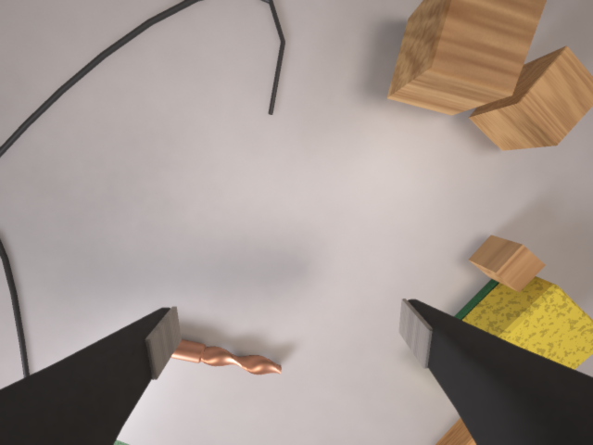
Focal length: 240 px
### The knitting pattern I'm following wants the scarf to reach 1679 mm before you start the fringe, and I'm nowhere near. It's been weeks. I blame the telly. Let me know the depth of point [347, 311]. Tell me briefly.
Roughly 183 mm.

